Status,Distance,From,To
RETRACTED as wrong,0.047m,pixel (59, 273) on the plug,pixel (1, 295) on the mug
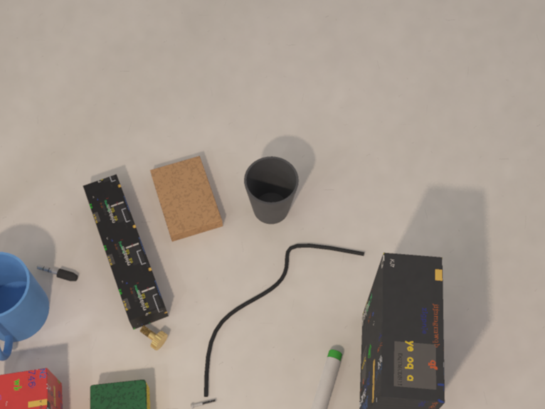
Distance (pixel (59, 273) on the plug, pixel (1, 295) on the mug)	0.079m.
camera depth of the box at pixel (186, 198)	1.056m.
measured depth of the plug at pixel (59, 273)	1.015m.
